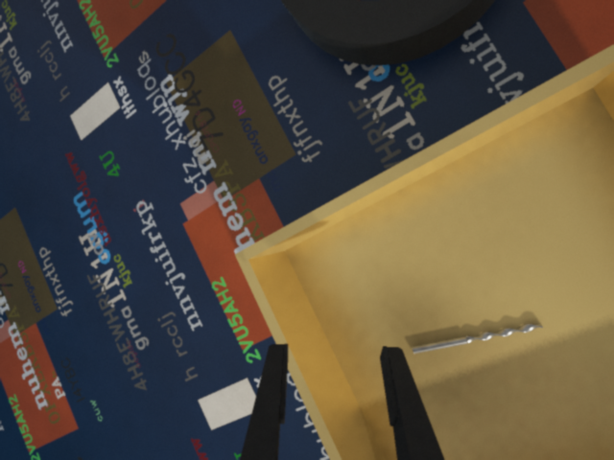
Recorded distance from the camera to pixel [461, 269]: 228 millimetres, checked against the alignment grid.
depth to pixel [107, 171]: 320 millimetres.
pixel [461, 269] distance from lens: 228 millimetres.
